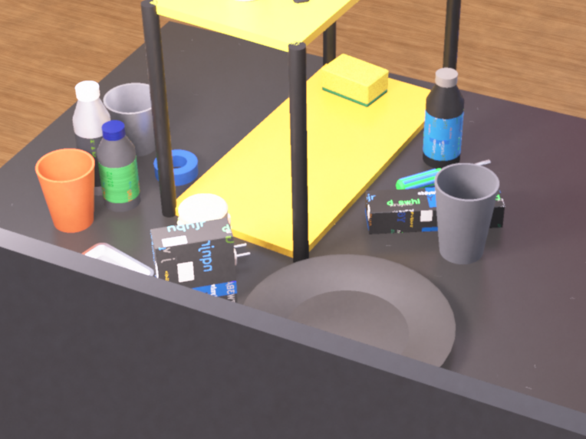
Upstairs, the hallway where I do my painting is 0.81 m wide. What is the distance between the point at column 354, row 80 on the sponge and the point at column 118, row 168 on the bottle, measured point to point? 0.41 m.
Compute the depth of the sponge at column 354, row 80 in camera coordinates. 1.89 m.
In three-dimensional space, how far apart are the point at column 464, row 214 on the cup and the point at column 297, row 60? 0.3 m.
